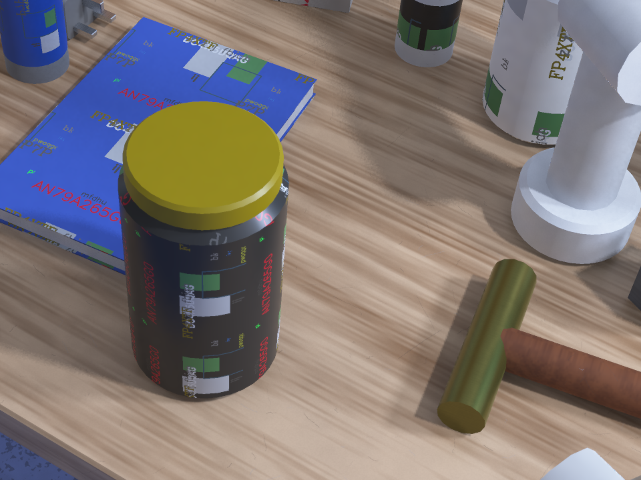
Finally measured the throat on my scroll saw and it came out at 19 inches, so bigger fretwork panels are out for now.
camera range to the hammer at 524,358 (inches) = 26
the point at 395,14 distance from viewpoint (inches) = 35
